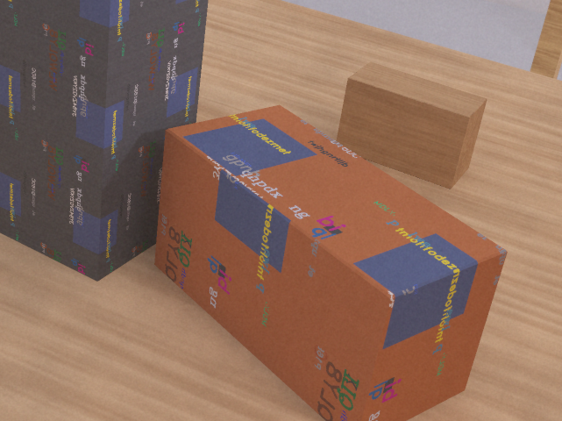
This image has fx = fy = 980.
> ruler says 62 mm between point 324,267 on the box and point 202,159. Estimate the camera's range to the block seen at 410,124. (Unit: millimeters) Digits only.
438
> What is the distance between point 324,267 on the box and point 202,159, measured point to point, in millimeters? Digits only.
62
